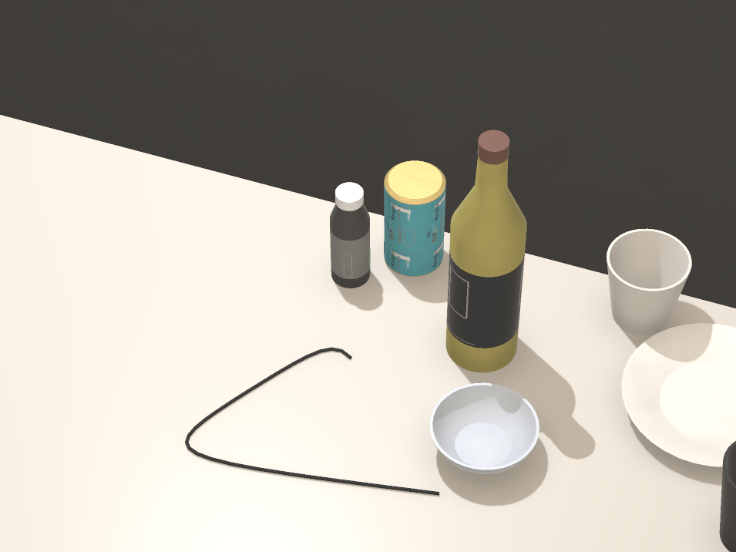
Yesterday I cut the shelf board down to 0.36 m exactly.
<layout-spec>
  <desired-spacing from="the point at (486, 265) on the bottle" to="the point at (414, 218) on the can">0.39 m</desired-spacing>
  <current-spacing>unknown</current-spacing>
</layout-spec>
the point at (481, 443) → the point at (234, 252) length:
0.38 m.
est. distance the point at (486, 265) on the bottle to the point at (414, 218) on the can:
0.17 m.
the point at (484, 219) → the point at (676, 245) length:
0.27 m.
